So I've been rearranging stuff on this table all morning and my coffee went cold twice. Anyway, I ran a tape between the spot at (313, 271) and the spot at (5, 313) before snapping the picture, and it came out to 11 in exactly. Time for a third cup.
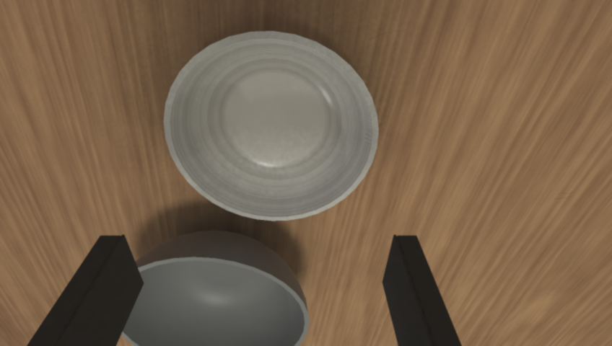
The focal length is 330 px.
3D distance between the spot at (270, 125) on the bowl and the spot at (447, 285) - 8 in
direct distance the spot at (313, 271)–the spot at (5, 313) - 11 in
